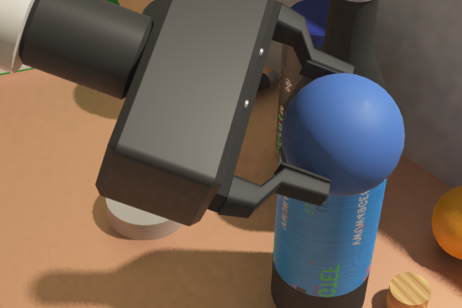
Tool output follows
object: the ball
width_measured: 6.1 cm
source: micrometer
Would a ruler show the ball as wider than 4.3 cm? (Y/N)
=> Y
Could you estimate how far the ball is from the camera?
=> approx. 40.7 cm
